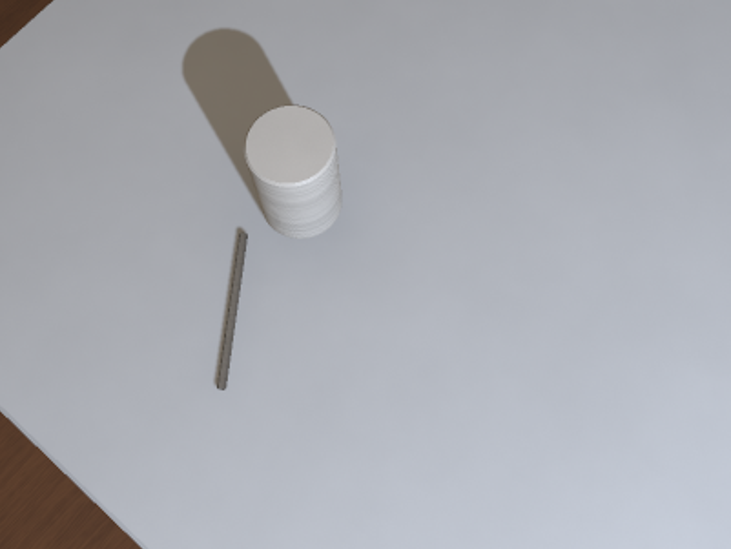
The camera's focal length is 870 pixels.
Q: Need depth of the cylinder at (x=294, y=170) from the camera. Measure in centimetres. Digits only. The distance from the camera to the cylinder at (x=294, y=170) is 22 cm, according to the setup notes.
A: 22
